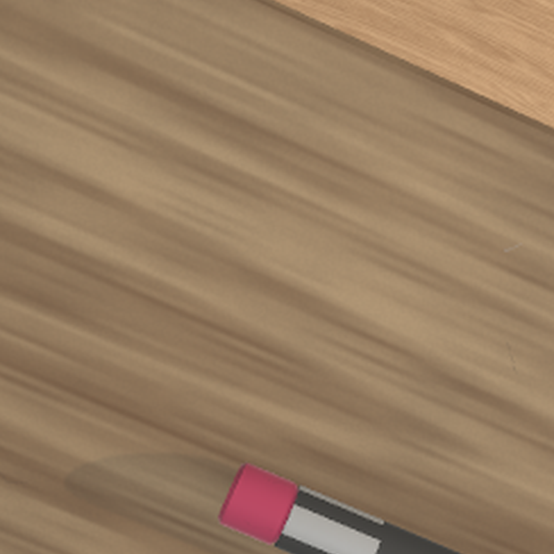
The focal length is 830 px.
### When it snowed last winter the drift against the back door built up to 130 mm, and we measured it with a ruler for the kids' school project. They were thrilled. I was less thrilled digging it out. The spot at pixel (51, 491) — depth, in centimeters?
Roughly 17.8cm.

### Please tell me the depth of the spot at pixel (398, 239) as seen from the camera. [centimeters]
About 17.1cm from the camera.

